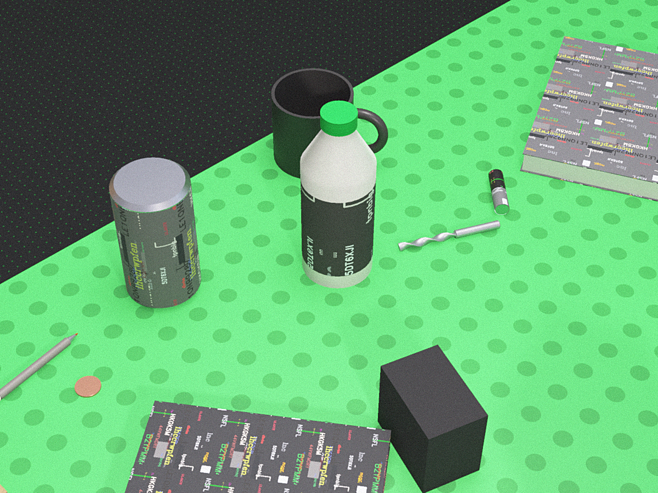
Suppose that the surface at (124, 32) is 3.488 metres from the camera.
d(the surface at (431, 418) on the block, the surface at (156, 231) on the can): 0.346 metres
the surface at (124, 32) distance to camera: 3.488 metres
